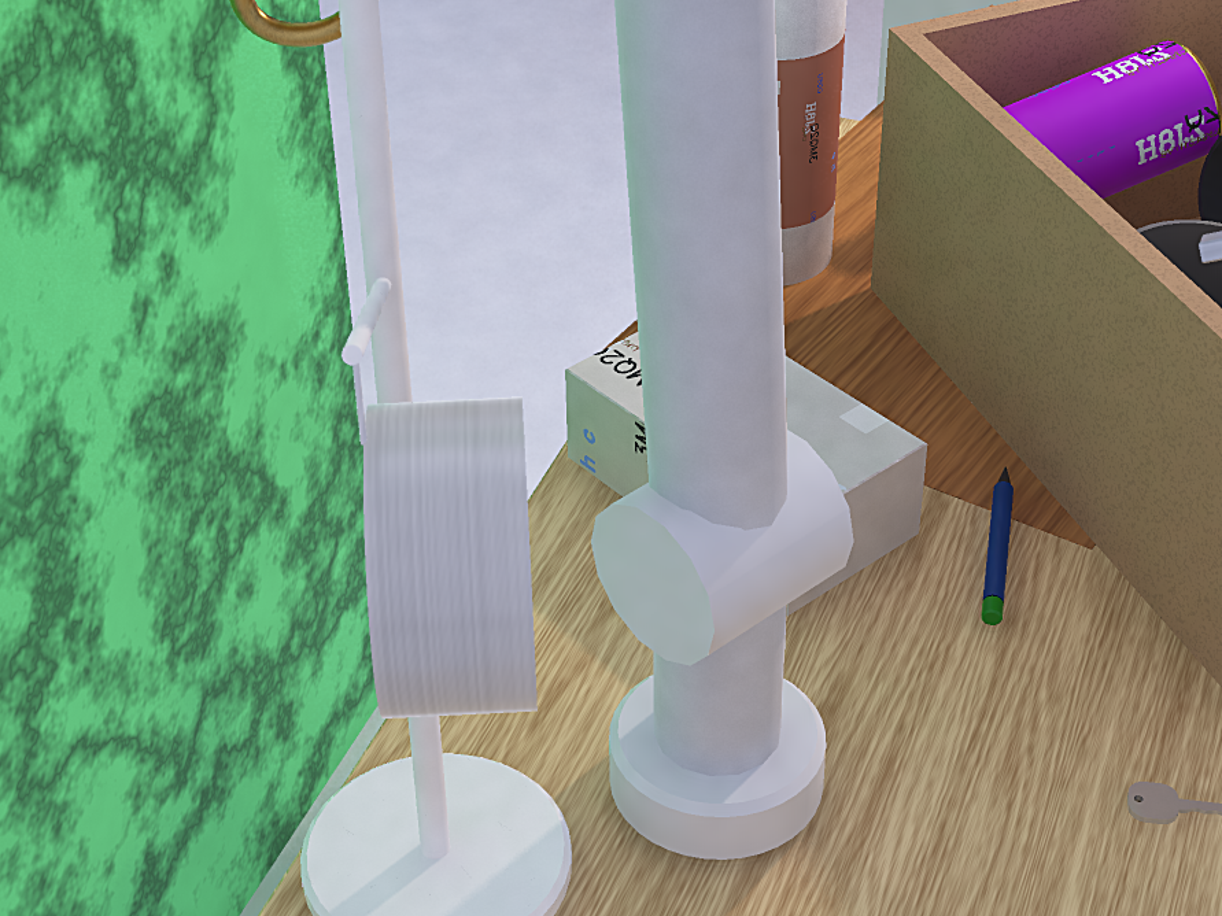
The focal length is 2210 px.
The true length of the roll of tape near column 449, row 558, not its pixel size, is 95 millimetres.
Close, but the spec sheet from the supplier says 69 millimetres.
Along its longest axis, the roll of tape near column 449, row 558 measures 69 millimetres.
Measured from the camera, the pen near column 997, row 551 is 799 millimetres away.
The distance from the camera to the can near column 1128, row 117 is 845 millimetres.
